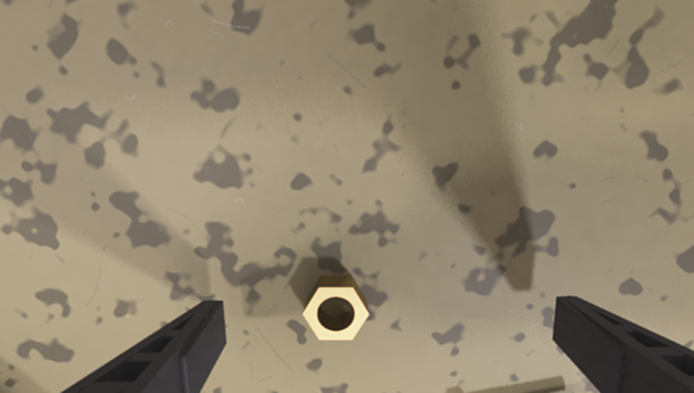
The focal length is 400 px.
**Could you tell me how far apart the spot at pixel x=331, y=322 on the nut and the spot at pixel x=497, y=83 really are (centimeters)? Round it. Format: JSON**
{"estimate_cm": 8}

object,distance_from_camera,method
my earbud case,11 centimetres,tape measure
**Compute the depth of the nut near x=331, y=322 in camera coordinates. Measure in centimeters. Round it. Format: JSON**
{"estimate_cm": 12}

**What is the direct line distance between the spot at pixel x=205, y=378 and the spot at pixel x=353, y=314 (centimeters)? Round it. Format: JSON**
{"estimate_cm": 4}

